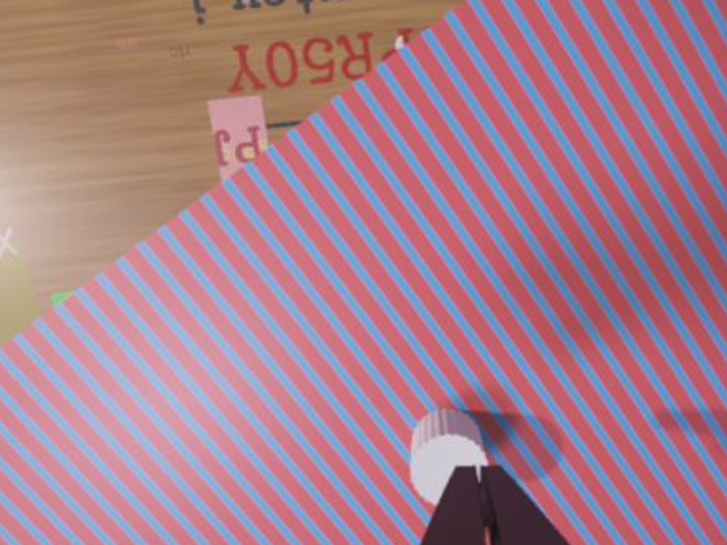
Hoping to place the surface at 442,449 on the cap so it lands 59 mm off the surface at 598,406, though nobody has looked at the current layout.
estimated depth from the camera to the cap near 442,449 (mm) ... 141
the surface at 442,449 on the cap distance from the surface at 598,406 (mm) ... 58
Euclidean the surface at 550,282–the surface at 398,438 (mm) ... 73
